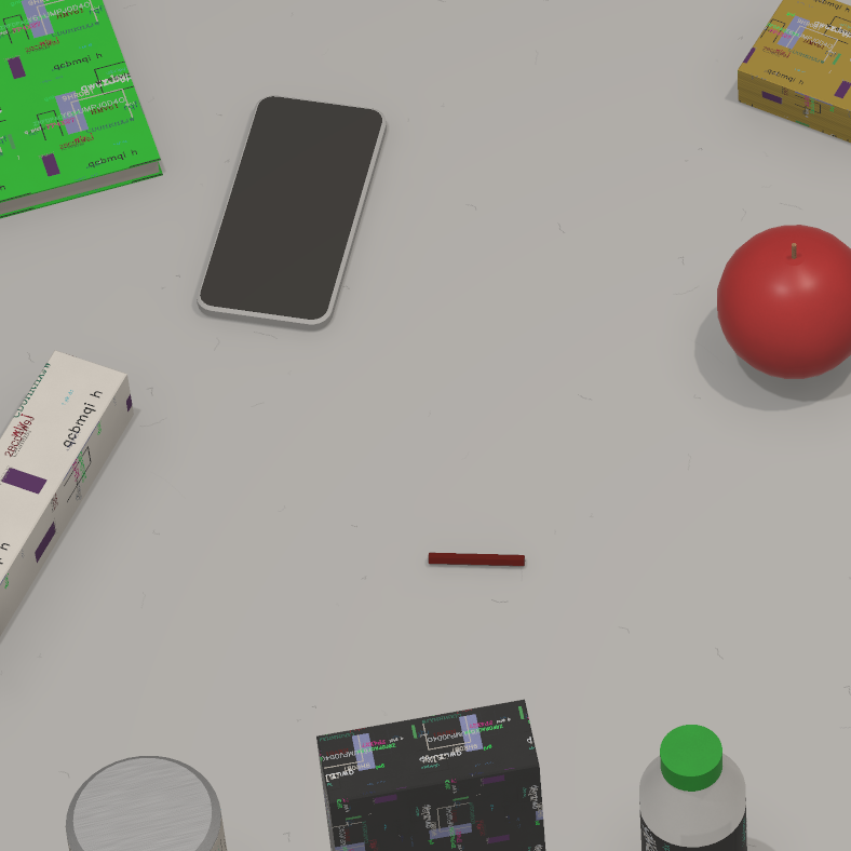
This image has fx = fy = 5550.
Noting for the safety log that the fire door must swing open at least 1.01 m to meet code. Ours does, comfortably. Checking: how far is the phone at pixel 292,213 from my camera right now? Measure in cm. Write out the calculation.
True size: about 7.5 cm
Endpoints: (228, 193), (356, 231)
Size in pixels = sqrt((356 - 228)^2 + (231 - 193)^2) = 134 px
Depth = focal length * true size / size in pixels = 5550 * 7.5 / 134 = 310.6 cm
